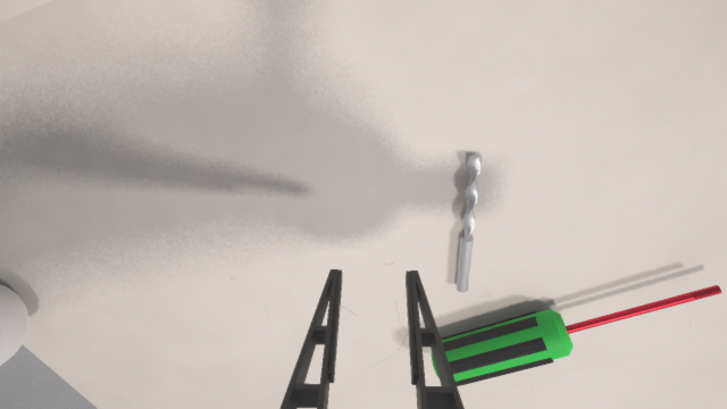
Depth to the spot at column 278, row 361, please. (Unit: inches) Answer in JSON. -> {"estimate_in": 9.7}
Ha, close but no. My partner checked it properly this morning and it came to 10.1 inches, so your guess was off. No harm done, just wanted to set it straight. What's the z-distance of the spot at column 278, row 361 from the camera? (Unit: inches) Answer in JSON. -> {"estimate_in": 10.1}
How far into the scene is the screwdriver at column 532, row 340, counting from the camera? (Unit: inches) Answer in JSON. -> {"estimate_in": 8.1}
